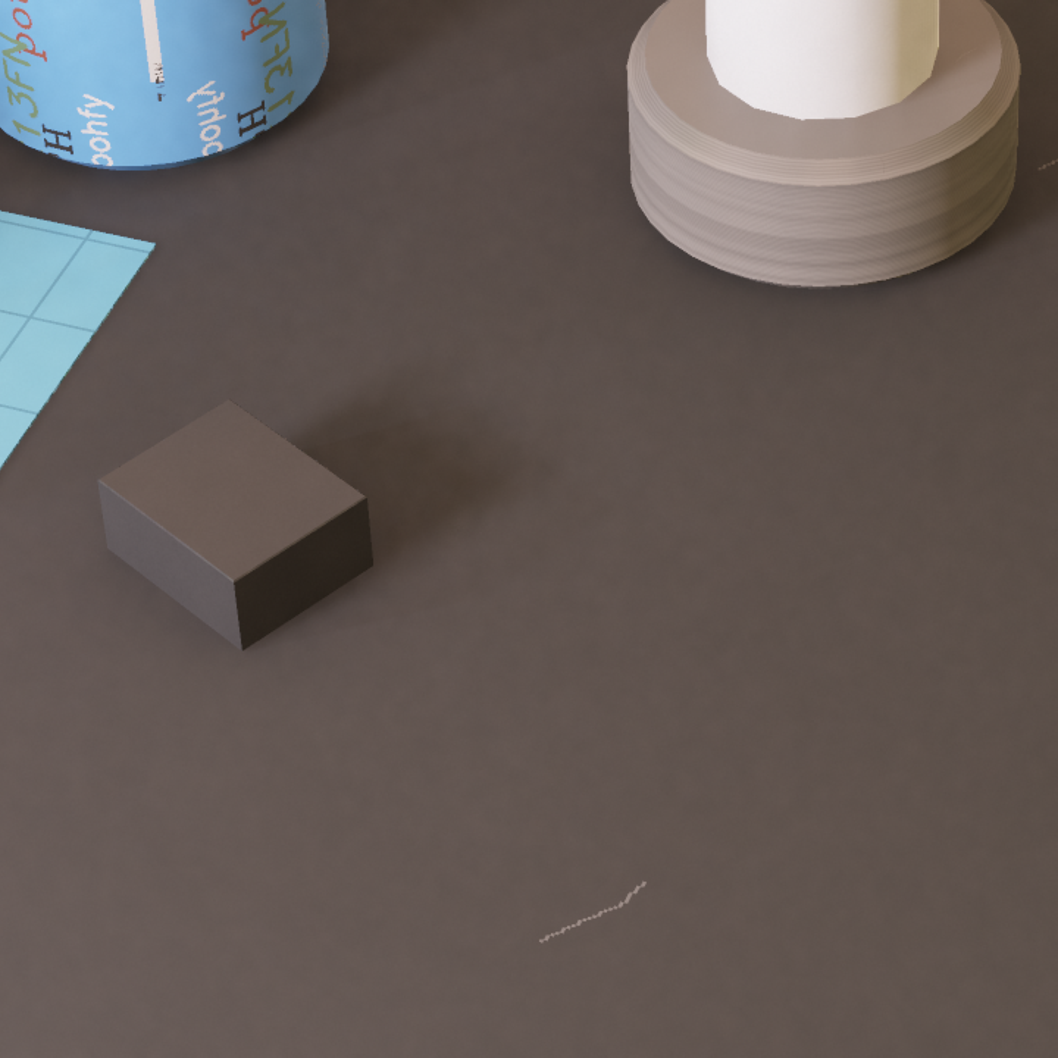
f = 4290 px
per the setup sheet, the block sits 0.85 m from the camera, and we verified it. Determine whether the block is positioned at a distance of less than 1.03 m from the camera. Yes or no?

Yes.

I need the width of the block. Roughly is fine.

0.05 m.

